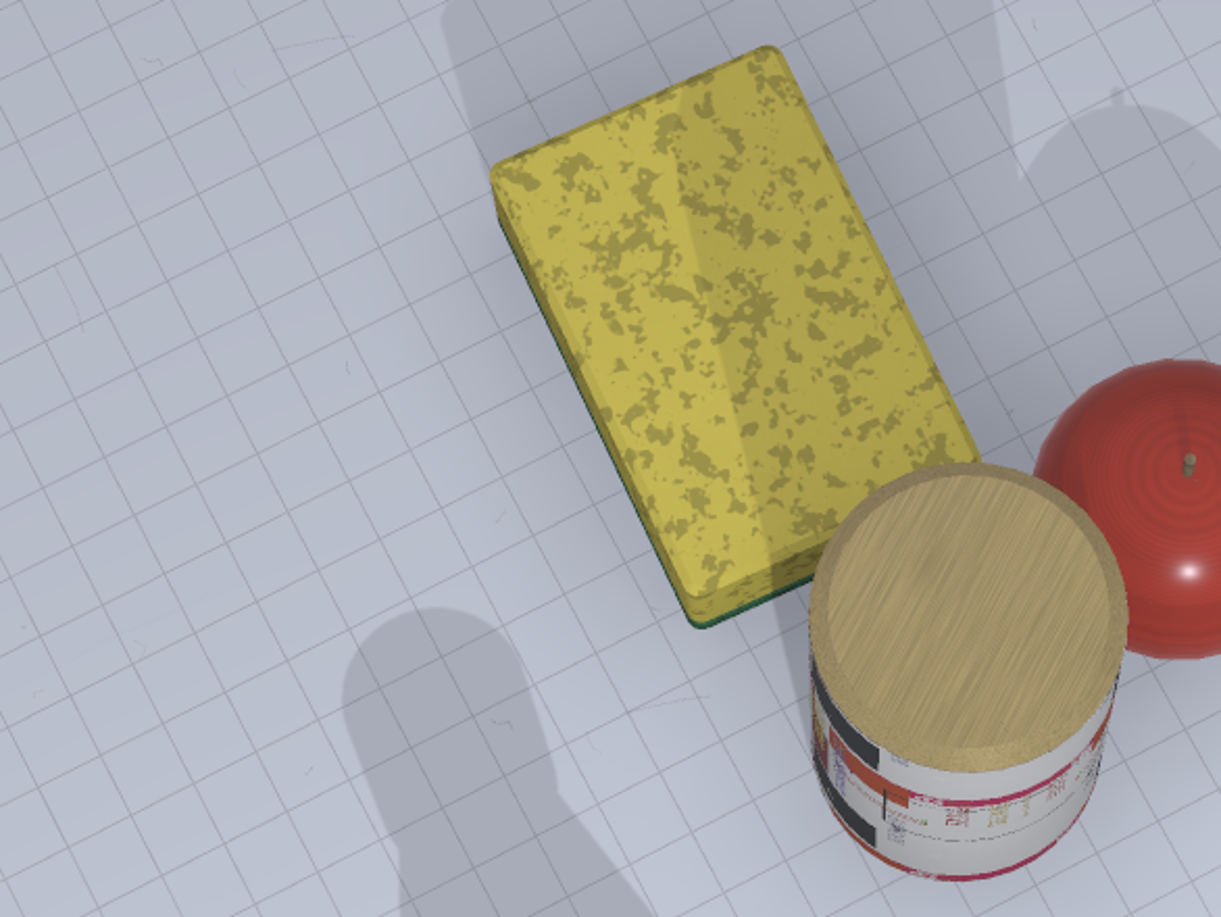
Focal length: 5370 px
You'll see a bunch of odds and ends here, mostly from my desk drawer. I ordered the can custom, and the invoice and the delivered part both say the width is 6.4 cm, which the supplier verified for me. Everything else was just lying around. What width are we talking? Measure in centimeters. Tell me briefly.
You said it's 6.4 cm.
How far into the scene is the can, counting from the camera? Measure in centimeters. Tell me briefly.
That's 110.5 cm.
